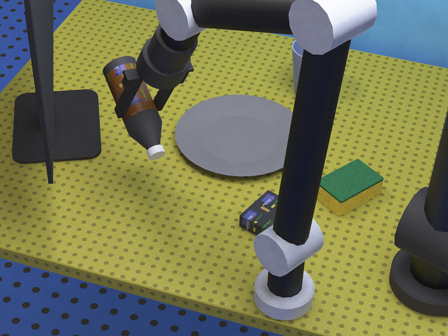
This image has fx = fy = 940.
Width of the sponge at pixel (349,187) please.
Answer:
0.08 metres
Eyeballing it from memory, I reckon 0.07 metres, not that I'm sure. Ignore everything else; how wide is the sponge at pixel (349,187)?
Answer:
0.08 metres
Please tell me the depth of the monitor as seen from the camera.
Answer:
1.92 metres
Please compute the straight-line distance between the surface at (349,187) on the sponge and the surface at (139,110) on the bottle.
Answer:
0.41 metres
